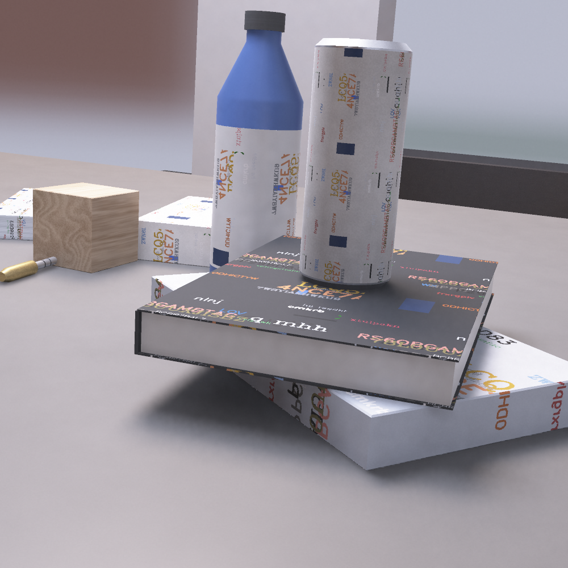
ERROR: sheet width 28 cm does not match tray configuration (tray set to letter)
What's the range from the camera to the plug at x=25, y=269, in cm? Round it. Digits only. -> 64
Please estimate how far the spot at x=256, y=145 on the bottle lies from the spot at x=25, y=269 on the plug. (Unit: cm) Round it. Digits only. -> 20
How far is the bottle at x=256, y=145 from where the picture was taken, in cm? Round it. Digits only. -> 61
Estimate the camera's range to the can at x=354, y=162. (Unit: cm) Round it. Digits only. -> 45
